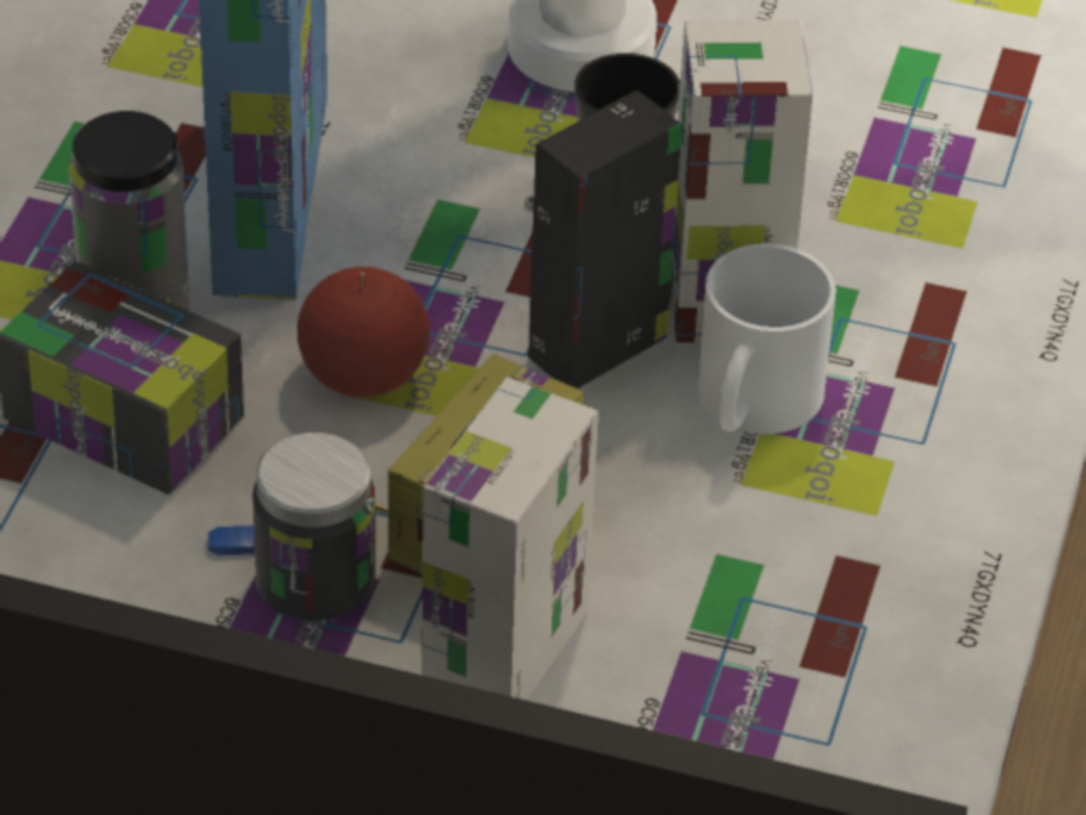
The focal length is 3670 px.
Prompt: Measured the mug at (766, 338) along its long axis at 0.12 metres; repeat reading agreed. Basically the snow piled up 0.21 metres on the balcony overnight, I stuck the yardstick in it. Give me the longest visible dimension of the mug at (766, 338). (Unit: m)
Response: 0.12 metres

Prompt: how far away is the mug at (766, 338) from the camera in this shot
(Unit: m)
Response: 2.3 metres

